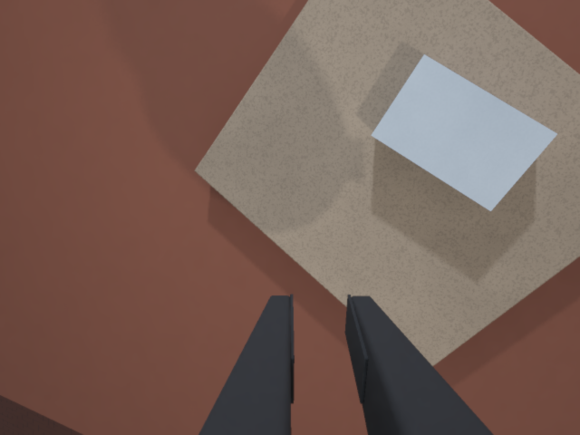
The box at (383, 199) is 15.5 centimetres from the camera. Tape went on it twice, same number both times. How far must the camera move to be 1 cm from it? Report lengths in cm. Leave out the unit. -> 14.5
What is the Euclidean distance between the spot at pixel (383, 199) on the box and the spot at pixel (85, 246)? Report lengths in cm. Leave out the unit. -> 18.7
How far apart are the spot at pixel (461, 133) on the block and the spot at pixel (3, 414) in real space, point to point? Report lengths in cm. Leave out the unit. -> 167.8
